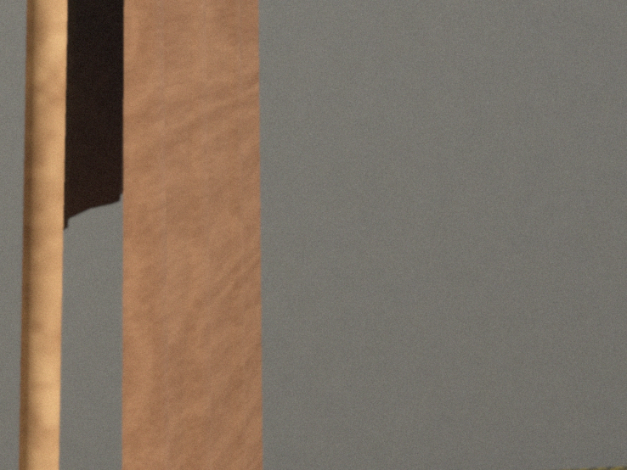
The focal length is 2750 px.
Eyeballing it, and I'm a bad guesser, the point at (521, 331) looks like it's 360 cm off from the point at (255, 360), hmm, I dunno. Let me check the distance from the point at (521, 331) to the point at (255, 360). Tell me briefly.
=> Estimated: 397 cm.
